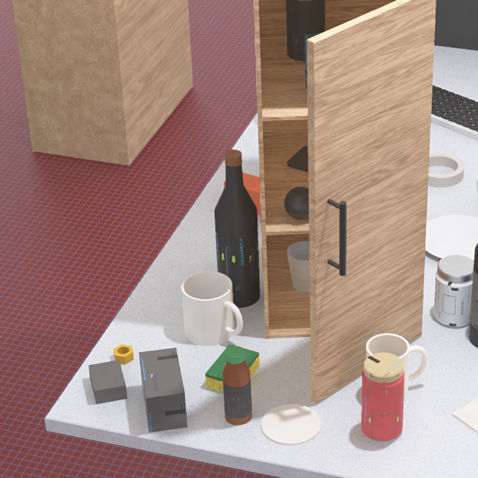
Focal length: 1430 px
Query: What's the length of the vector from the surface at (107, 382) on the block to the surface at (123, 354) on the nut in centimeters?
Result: 9cm
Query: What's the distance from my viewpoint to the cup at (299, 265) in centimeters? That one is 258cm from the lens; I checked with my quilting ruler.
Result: 258cm
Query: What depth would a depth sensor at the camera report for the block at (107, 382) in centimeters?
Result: 237cm
